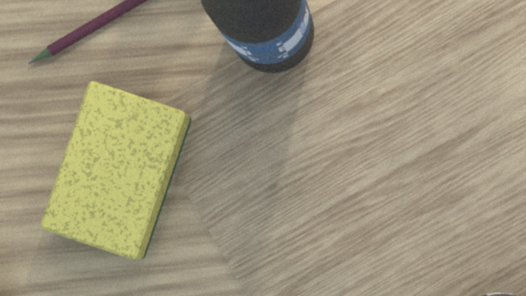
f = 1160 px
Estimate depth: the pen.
82.4cm
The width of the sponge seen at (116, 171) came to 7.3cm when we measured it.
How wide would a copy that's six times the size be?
43.8cm
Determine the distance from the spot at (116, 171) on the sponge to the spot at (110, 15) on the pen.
11.5cm
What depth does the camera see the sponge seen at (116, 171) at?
79.2cm
